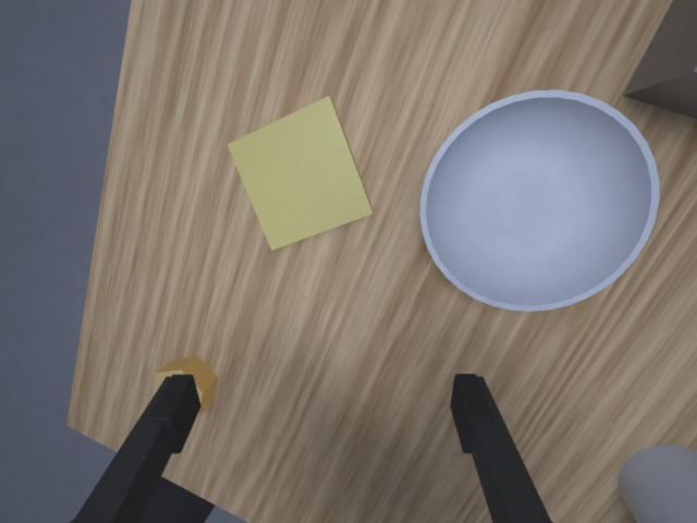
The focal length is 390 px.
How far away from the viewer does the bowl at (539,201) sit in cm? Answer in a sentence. The camera sees the bowl at (539,201) at a depth of 20.8cm.
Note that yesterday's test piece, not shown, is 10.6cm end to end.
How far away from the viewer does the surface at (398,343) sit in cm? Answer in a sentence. The surface at (398,343) has a depth from the camera of 25.2cm.
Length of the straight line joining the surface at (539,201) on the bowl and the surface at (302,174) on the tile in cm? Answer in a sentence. Measured point to point, the surface at (539,201) on the bowl and the surface at (302,174) on the tile are 13.4cm apart.
